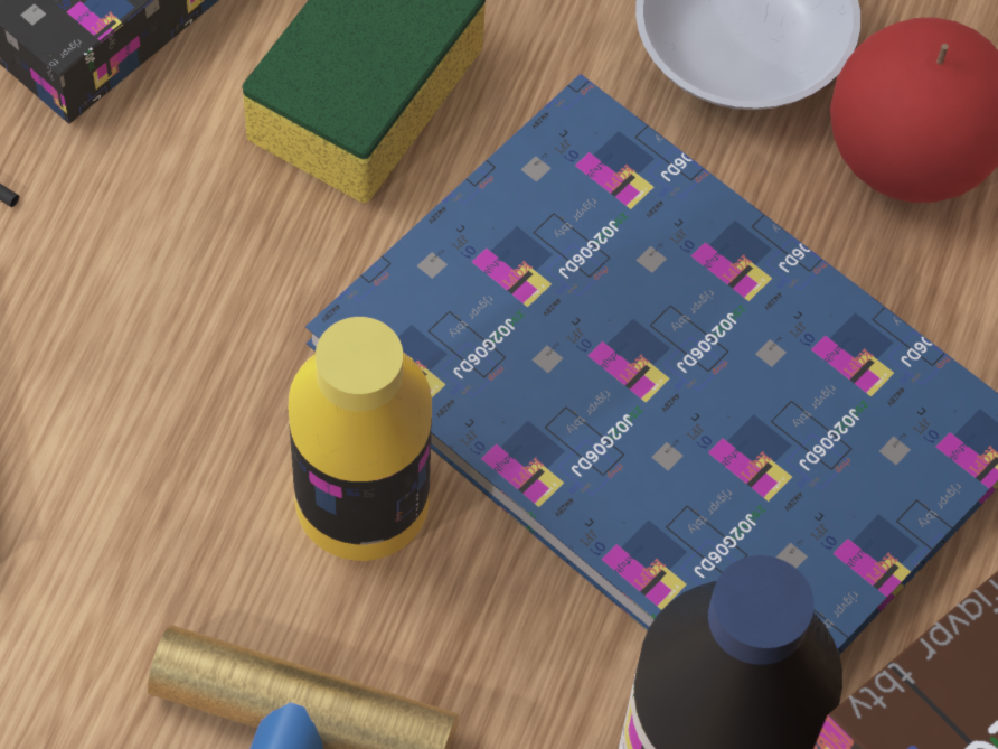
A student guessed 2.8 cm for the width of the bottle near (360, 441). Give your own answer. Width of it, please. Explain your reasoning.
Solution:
Depth ≈ 95.4 cm
Edge pixels: (290, 438), (430, 438)
Apparent size = 430 − 290 = 140 px
Focal length ≈ 2700 px
Physical size = depth × apparent size / focal length = 95.4 × 140 / 2700 = 4.9 cm
